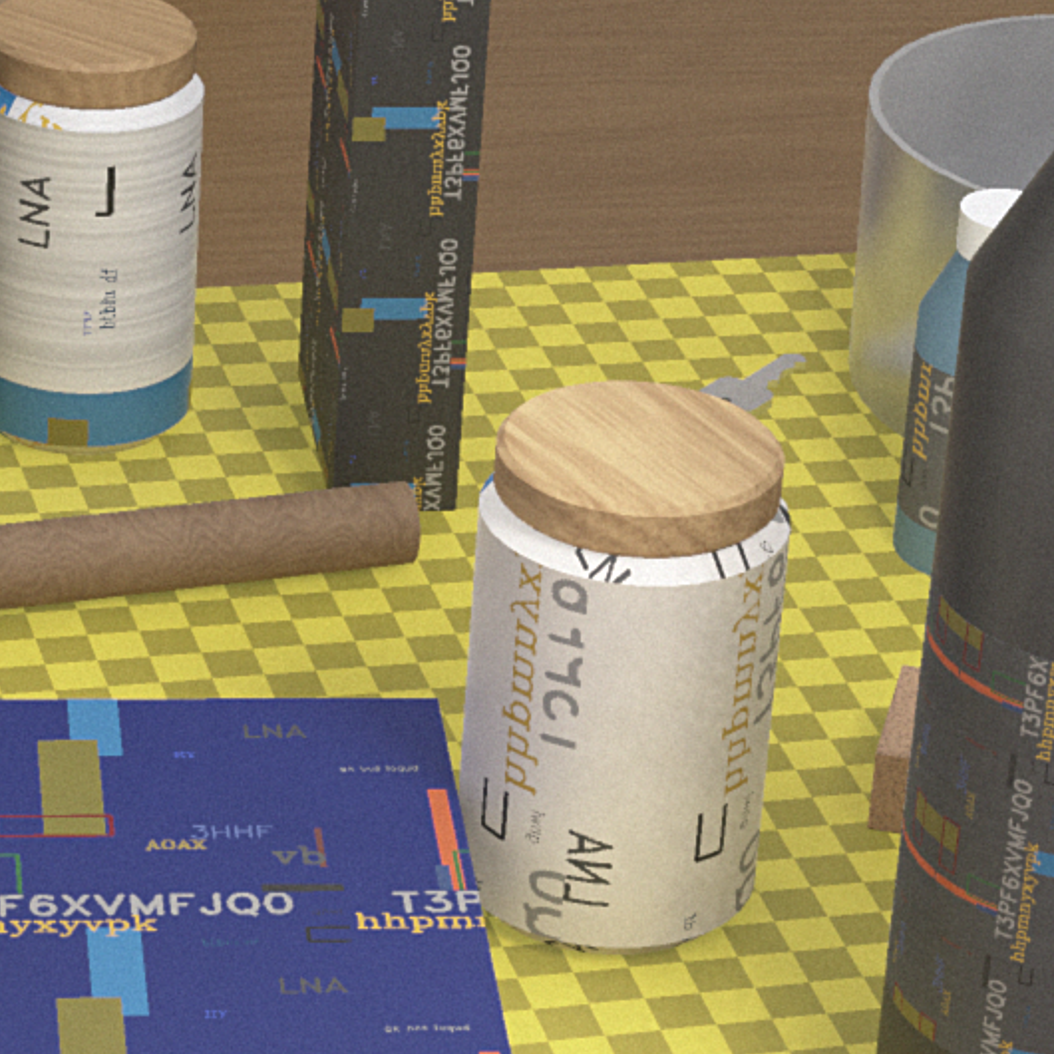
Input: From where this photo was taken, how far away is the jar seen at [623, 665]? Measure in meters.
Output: 1.34
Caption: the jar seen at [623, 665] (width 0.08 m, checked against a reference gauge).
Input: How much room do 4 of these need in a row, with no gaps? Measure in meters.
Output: 0.32
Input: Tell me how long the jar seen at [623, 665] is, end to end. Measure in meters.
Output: 0.15
